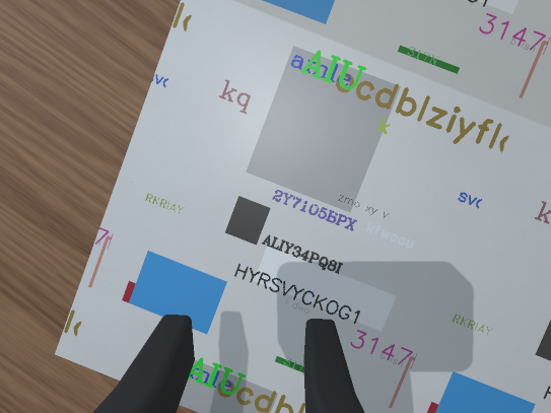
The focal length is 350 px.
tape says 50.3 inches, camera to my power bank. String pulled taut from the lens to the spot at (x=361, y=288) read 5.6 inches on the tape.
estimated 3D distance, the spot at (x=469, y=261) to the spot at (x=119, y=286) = 5.8 inches
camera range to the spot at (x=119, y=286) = 6 inches
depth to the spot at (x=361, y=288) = 5.6 inches
